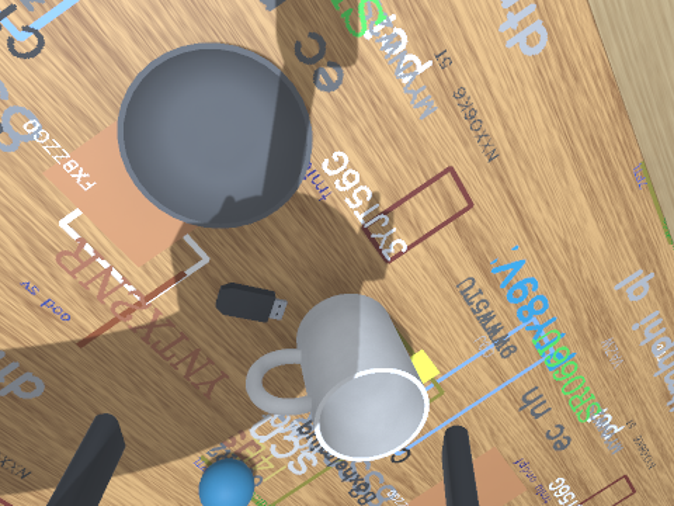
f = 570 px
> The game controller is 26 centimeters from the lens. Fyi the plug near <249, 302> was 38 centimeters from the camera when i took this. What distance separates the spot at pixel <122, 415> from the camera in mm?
411mm
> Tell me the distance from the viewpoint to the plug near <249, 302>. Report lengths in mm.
380mm
